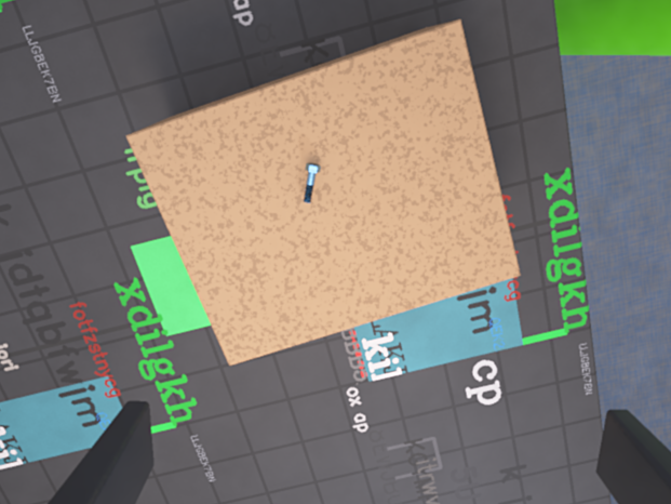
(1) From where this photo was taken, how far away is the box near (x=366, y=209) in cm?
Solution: 27.6 centimeters
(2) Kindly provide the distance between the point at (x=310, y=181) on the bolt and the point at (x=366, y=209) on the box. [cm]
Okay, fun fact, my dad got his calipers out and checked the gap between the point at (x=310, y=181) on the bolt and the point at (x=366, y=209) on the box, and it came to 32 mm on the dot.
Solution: 3.2 centimeters
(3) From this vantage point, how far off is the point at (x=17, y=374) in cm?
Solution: 40.3 centimeters
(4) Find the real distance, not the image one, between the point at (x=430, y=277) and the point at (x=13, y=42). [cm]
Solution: 27.7 centimeters
